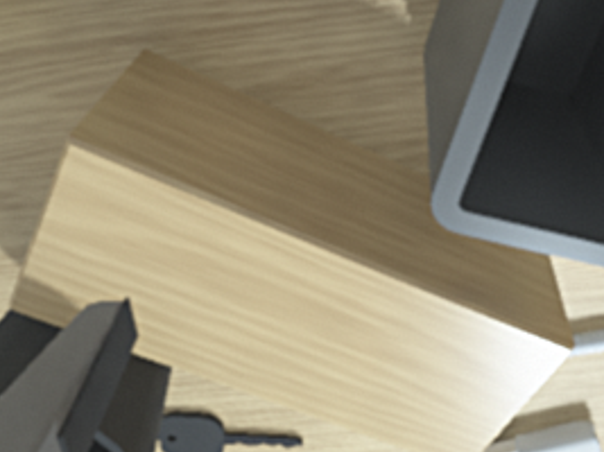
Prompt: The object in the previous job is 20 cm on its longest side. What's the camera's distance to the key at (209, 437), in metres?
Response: 0.324

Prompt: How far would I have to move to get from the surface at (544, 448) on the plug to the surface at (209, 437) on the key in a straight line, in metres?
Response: 0.141

